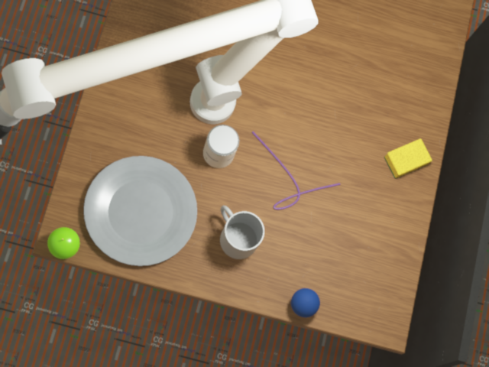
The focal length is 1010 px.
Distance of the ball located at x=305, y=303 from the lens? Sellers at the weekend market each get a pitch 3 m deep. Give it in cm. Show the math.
Actual size: about 6.4 cm
Opposite edges: (291, 302), (319, 302)
Size in pixels = 319 - 291 = 28 px
Distance from the camera = focal length * actual size / size in pixels = 1010 * 6.4 / 28 = 230.9 cm
